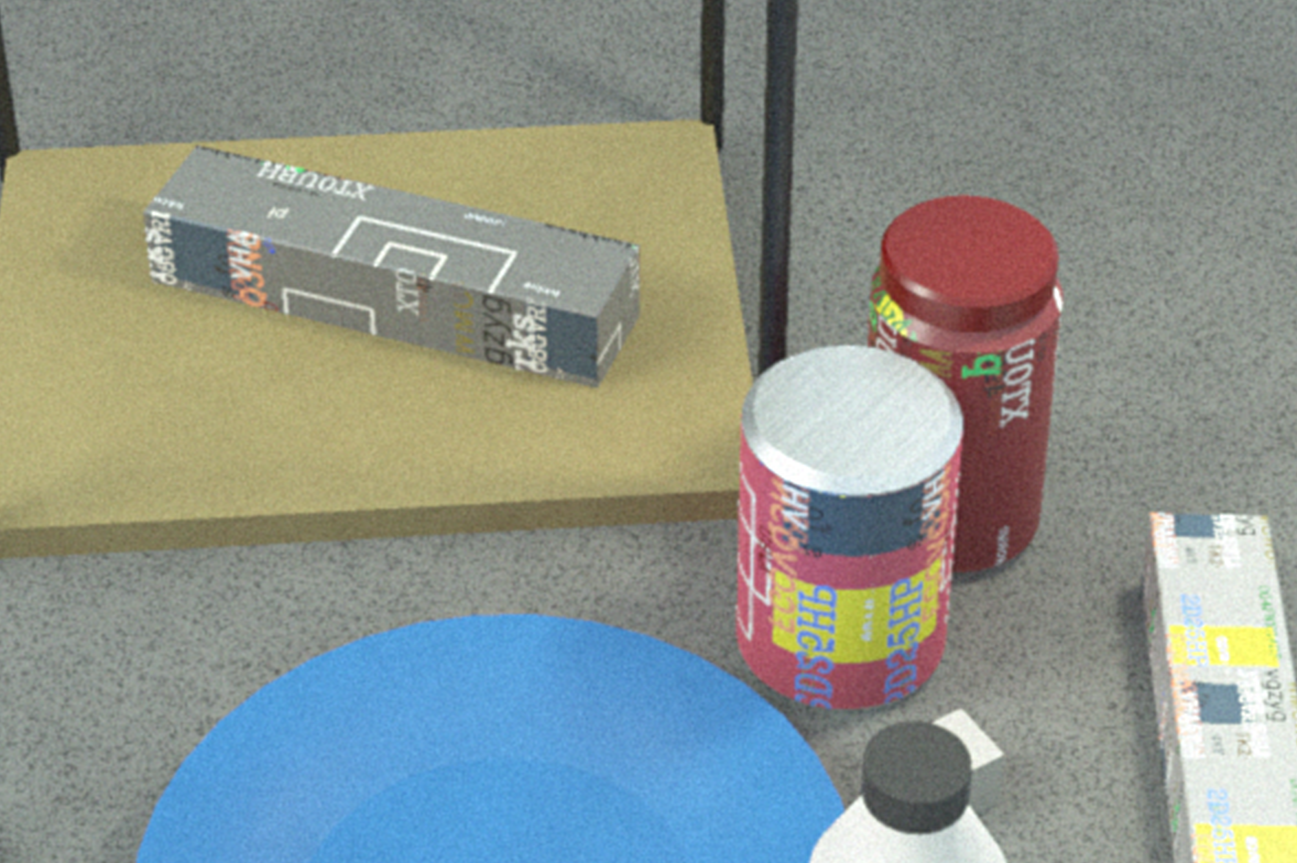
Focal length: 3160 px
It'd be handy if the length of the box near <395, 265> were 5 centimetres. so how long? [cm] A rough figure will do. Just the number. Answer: 20
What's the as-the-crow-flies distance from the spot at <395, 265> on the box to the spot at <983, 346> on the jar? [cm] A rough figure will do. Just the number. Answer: 25
